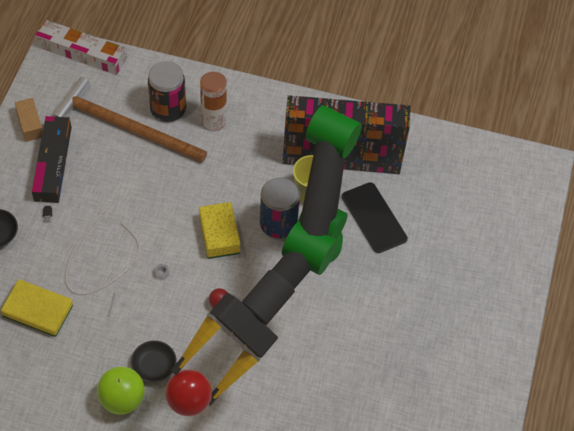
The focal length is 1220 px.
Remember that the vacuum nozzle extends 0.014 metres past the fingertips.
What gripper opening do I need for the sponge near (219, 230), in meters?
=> 0.07
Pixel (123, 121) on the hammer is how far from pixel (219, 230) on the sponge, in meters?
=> 0.33
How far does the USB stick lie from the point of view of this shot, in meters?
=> 2.4
